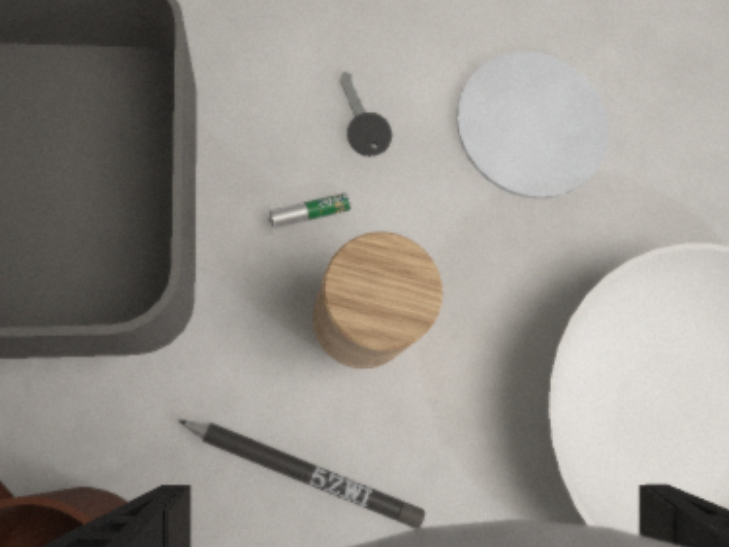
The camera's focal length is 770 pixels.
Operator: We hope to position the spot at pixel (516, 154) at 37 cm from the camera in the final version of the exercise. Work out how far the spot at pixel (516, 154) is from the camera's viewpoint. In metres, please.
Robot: 0.452 m
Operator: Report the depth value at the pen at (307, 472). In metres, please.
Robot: 0.39 m
